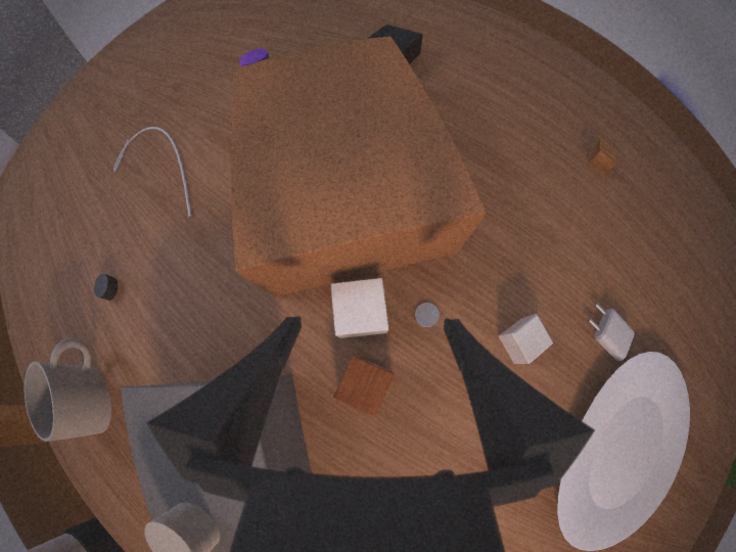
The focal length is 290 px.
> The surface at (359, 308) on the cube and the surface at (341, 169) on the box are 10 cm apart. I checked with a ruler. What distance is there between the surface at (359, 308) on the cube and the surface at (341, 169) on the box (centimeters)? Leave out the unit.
10
